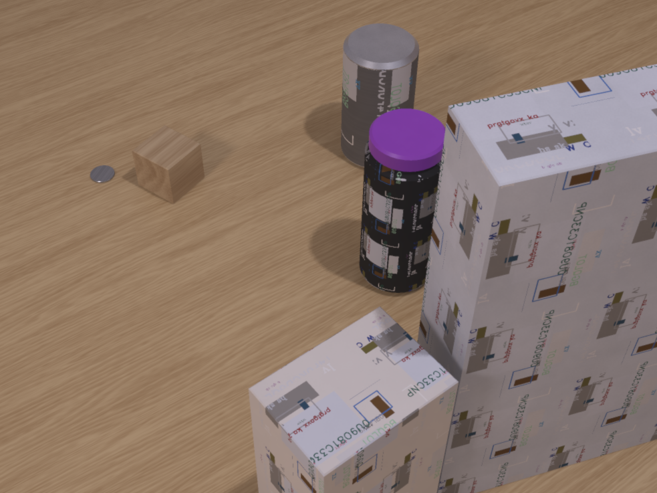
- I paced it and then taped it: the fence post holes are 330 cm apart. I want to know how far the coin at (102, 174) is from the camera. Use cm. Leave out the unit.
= 86.4
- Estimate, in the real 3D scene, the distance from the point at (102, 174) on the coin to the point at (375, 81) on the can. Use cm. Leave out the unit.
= 27
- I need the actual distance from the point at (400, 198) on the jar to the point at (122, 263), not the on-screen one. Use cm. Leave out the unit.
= 25.7
